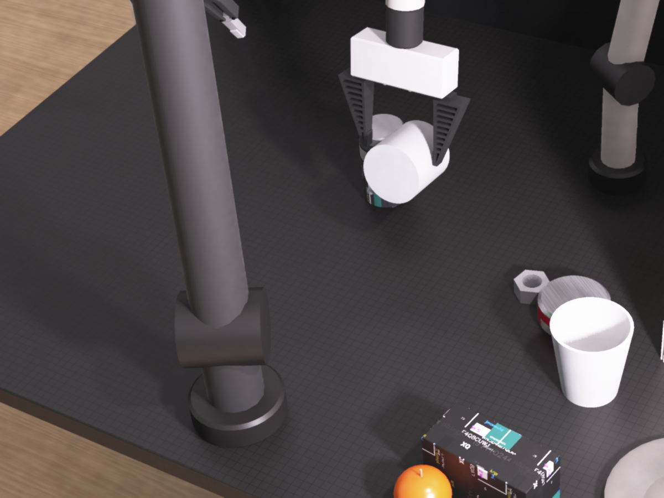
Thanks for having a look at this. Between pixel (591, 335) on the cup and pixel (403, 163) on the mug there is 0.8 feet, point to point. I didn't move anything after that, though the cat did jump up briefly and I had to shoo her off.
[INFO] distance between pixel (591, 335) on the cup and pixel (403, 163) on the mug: 0.8 feet
